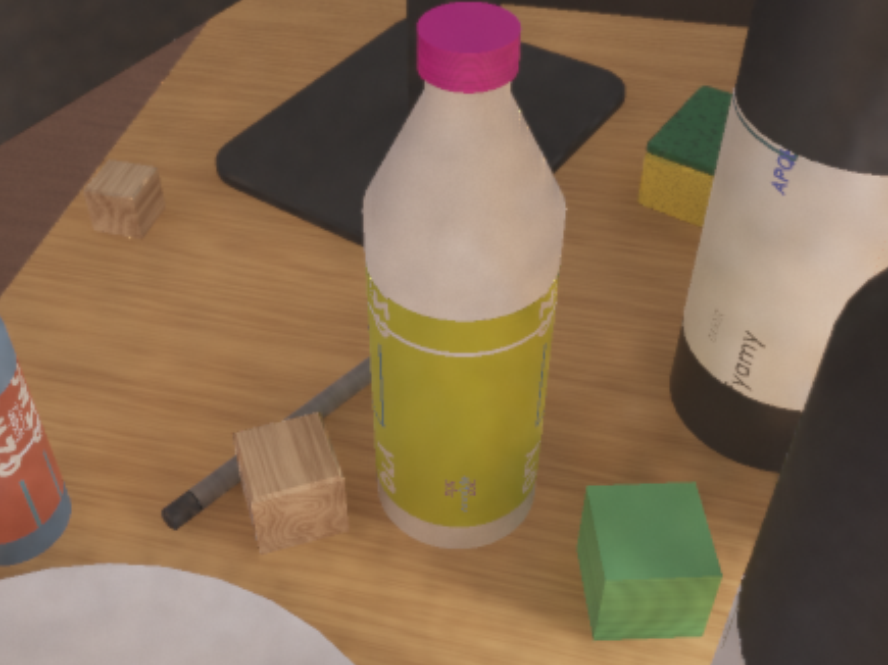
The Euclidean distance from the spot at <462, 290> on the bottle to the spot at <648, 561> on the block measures 0.124 metres.
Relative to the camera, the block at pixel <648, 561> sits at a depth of 0.38 metres.
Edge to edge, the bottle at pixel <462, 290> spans 0.063 metres.
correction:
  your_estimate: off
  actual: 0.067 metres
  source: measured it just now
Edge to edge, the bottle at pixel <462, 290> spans 0.067 metres.
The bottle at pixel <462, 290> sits 0.358 metres from the camera.
